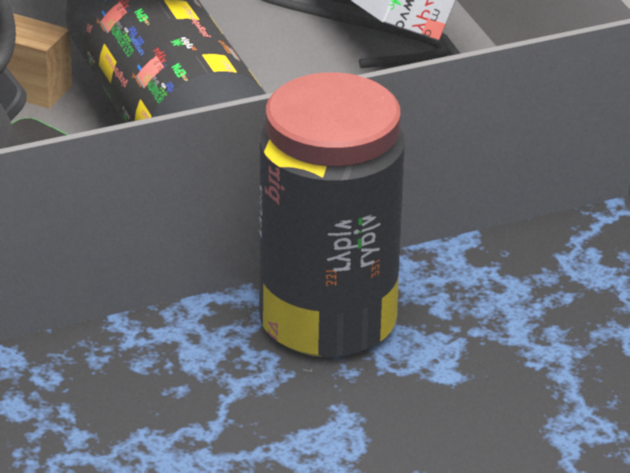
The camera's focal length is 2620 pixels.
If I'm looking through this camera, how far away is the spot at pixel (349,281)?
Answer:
The spot at pixel (349,281) has a depth from the camera of 1.37 m.
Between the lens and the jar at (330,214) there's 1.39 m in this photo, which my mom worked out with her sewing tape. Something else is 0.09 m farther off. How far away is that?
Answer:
That would be 1.48 m.
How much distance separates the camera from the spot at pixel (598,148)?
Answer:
Along the camera's viewing axis, the spot at pixel (598,148) is 1.56 m out.
